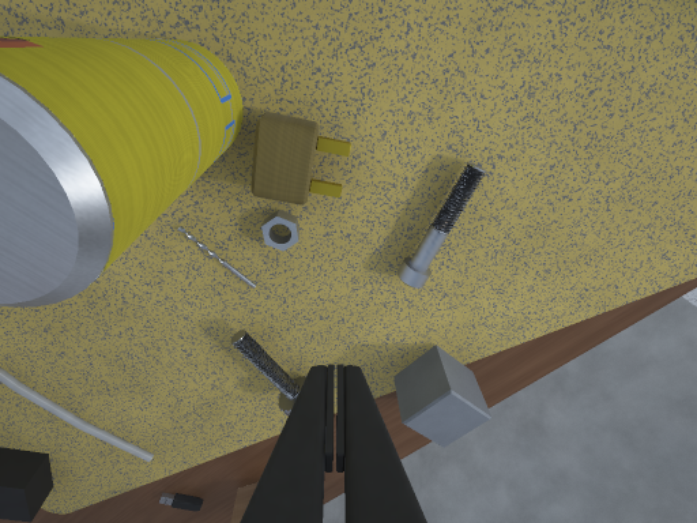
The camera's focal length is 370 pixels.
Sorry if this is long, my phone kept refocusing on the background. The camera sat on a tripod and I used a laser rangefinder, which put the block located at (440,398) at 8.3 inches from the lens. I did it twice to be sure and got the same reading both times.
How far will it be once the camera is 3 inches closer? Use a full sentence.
That would be 5.3 inches.
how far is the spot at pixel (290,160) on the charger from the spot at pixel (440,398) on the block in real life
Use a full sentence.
As the crow flies, the spot at pixel (440,398) on the block to the spot at pixel (290,160) on the charger is 6 inches.
